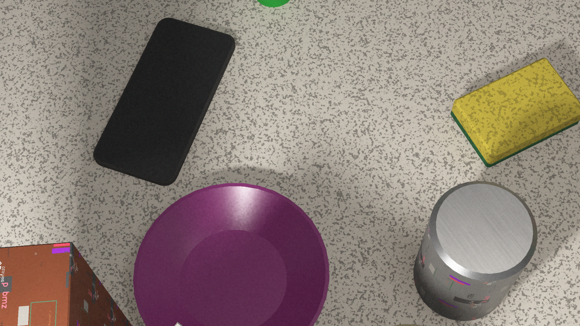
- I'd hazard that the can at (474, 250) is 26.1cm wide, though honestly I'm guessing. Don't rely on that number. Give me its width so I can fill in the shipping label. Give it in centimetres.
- about 7.1 cm
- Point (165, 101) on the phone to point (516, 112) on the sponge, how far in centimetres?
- about 30.1 cm
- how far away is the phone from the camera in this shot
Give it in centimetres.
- about 75.9 cm
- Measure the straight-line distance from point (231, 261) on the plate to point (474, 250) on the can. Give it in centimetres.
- about 20.6 cm
